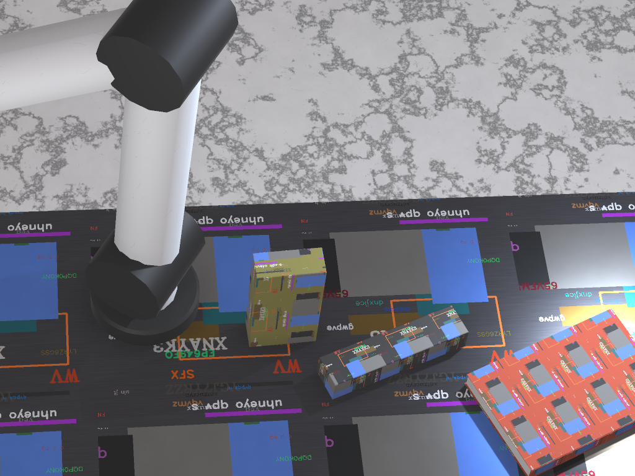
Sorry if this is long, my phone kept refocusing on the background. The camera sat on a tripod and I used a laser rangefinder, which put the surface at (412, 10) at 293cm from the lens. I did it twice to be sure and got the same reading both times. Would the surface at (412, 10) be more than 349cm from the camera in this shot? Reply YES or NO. NO
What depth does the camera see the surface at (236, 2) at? approximately 291cm
